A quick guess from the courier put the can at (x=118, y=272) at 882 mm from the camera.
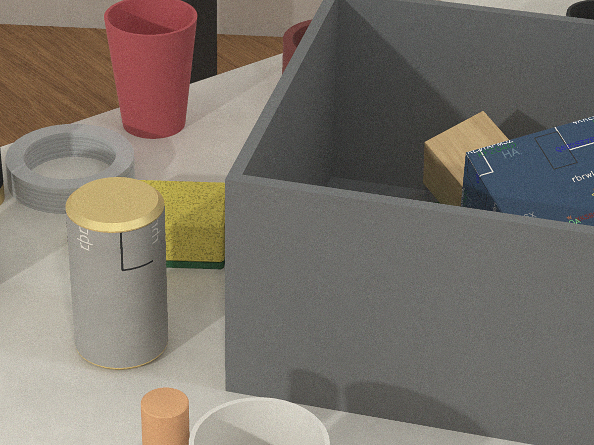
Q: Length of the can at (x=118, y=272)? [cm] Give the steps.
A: Distance ≈ 106.0 cm
Edge pixels: (114, 177), (120, 369)
Apparent size = √((120 − 114)² + (369 − 177)²) = 192 px
Focal length ≈ 1540 px
True size = distance × apparent size ÷ focal length = 106.0 × 192 ÷ 1540 = 13.2 cm
